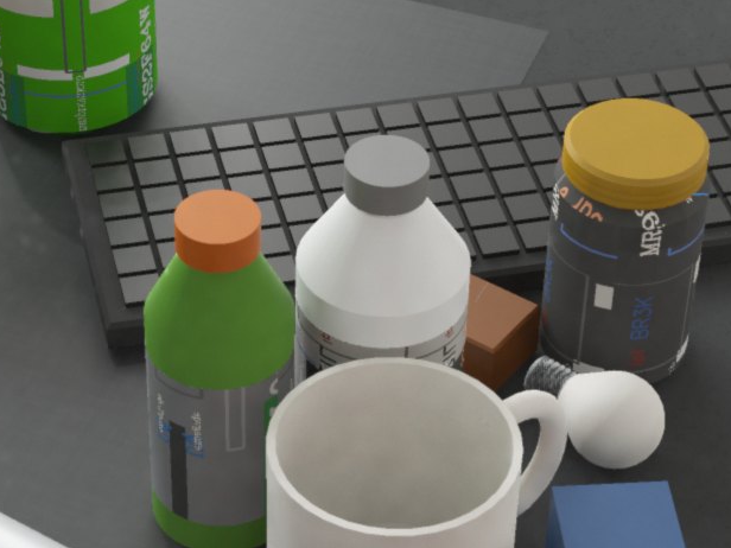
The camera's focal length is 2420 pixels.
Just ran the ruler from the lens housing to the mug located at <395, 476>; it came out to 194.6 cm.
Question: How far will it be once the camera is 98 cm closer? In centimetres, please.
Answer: 96.6 cm.

